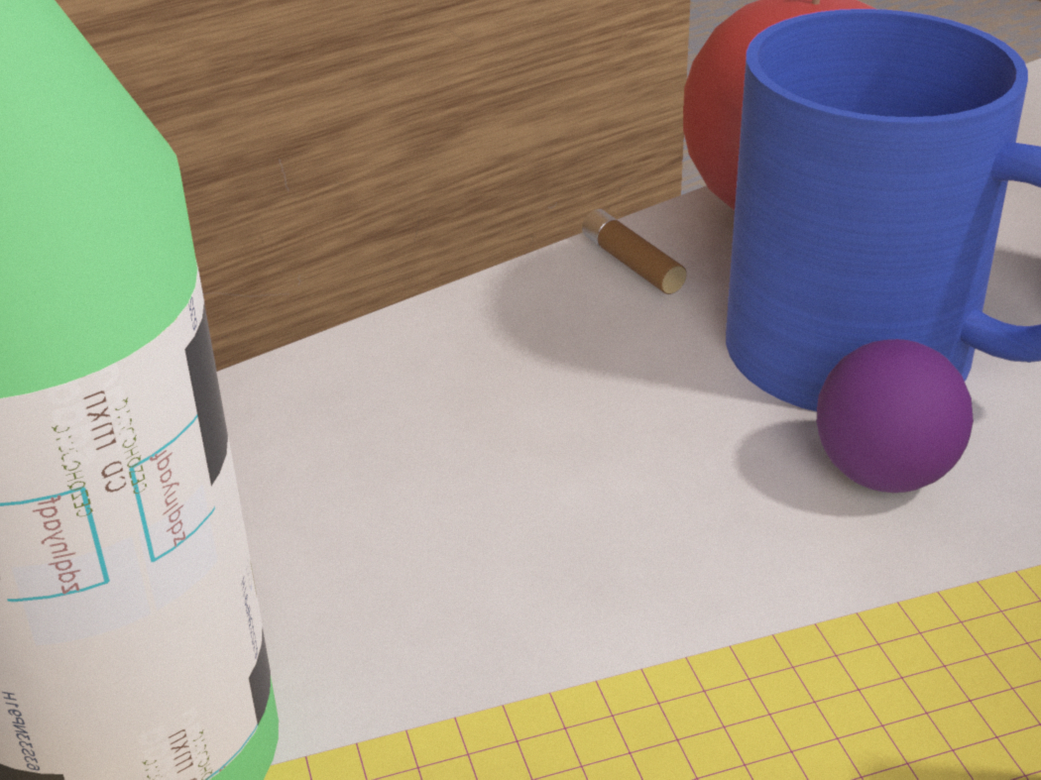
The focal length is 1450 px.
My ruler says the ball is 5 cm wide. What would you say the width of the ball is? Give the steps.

Physical size = 5.0 cm (given)
Answer: 5.0 cm
